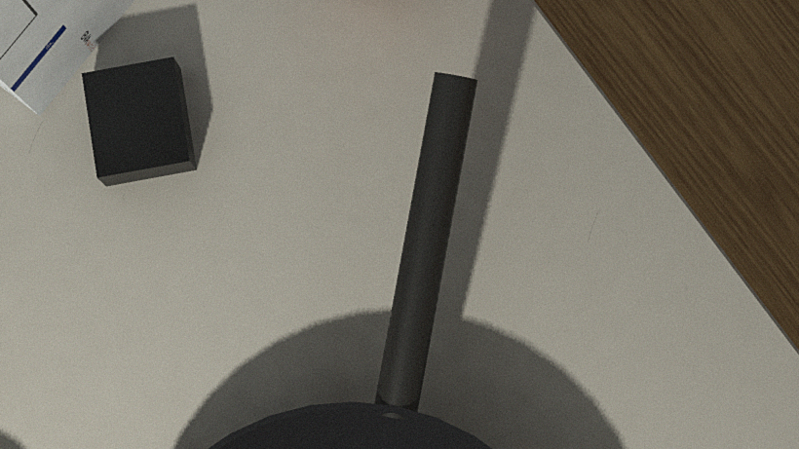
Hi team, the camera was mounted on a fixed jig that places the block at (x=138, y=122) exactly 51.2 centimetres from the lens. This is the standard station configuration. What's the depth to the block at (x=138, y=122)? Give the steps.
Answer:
Depth = 51.2 cm (given)
Answer: 51.2 cm
